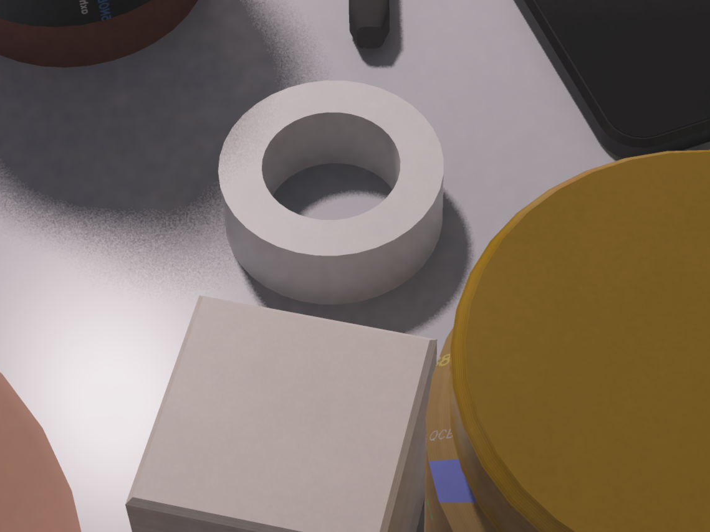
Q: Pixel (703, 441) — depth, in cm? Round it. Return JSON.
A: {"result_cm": 24}
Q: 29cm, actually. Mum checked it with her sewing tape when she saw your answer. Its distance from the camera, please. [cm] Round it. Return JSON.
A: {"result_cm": 29}
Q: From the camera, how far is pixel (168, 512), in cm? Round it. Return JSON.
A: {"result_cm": 42}
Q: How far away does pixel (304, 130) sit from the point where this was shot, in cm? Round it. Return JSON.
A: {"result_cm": 53}
